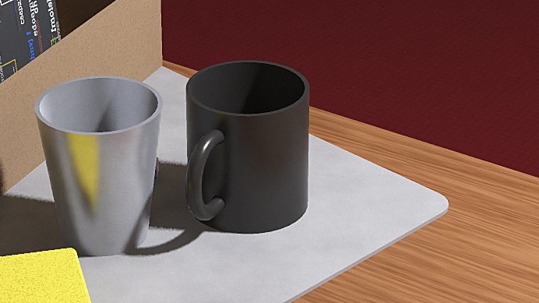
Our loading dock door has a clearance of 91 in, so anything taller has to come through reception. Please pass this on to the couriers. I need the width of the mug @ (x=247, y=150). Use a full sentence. Edge to edge, the mug @ (x=247, y=150) spans 3 in.
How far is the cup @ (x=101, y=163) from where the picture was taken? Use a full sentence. The cup @ (x=101, y=163) sits 42 in from the camera.
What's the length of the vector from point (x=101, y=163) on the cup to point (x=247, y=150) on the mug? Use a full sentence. Measured point to point, point (x=101, y=163) on the cup and point (x=247, y=150) on the mug are 3.7 in apart.
